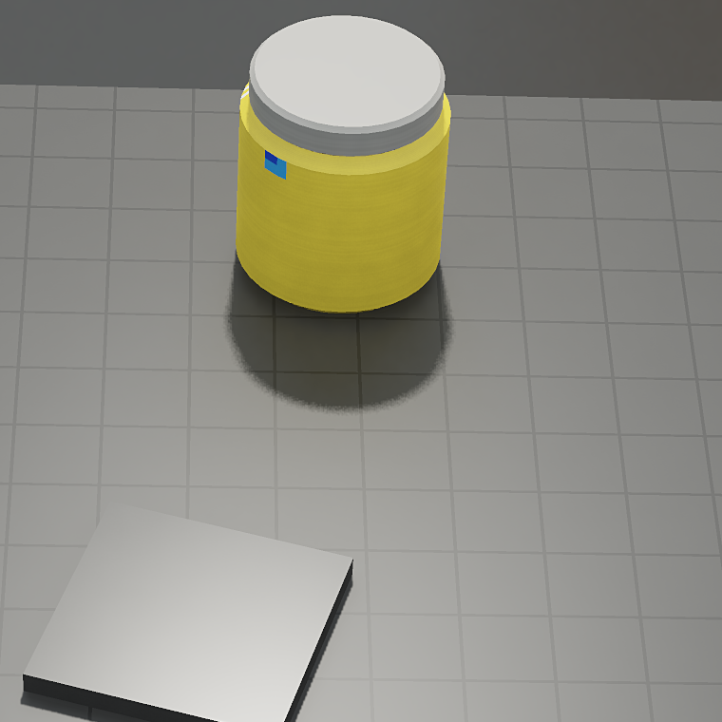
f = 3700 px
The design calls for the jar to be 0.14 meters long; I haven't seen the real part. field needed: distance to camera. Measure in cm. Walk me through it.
Real size ≈ 12.2 cm
Edges: (330, 313), (352, 16)
Size in the image = √((352 − 330)² + (313 − 16)²) = 298 px
Depth = focal length × real size / size in the image = 3700 × 12.2 / 298 = 151.5 cm
